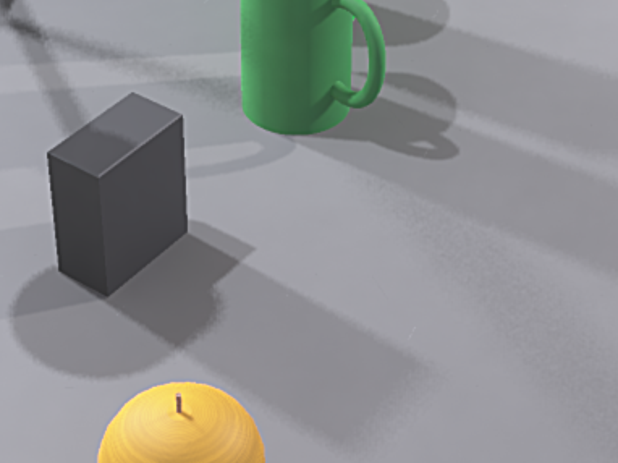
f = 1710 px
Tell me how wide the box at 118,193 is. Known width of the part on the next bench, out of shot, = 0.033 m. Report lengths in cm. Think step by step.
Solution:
Distance from the camera ≈ 89.7 cm
Endpoints: (51, 201), (185, 188)
Apparent size = √((185 - 51)² + (201 - 188)²) = 135 px
Real size = distance from the camera · apparent size / focal length = 89.7 · 135 / 1710 = 7.1 cm
